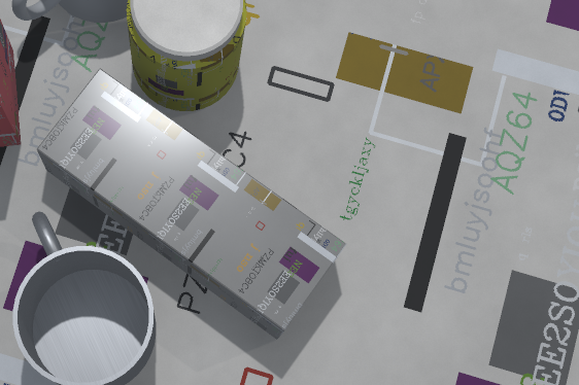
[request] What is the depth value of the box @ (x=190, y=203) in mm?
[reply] Roughly 855 mm.
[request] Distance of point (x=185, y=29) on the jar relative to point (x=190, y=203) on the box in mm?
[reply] Somewhere around 118 mm.
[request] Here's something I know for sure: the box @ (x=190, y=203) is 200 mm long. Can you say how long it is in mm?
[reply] 200 mm end to end.
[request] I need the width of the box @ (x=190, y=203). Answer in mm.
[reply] 78 mm wide.
